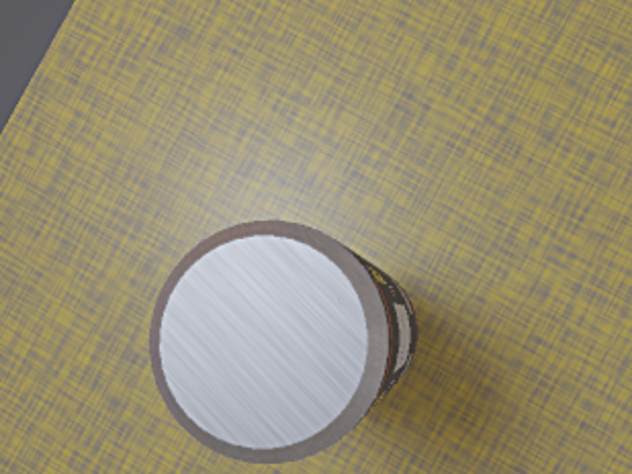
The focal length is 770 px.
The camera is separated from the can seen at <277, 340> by 16.3 centimetres.
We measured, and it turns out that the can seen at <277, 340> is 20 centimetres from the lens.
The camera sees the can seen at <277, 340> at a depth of 20 centimetres.
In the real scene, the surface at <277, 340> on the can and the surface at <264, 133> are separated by 19.6 centimetres, point to point.
